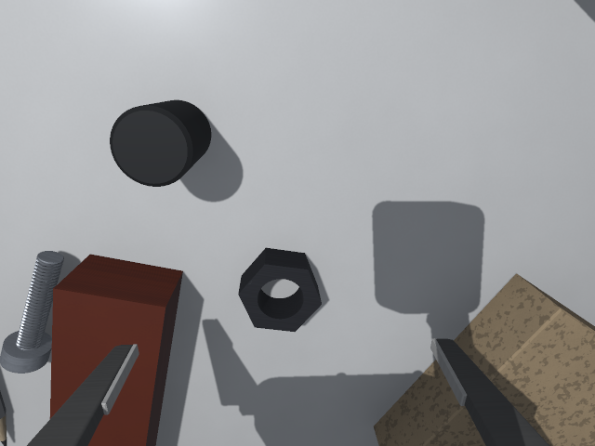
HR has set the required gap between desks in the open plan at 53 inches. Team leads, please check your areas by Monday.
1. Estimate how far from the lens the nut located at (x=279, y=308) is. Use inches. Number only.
6.9
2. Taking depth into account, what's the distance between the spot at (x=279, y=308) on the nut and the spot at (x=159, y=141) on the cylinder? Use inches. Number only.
3.7
